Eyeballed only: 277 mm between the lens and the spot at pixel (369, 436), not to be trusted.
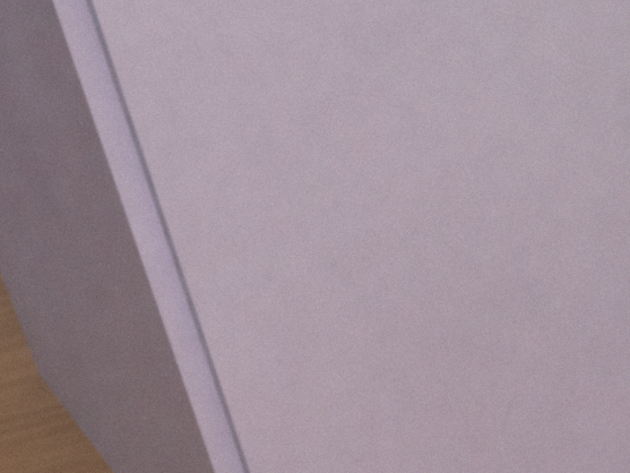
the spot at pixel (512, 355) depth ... 229 mm
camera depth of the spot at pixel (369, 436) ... 222 mm
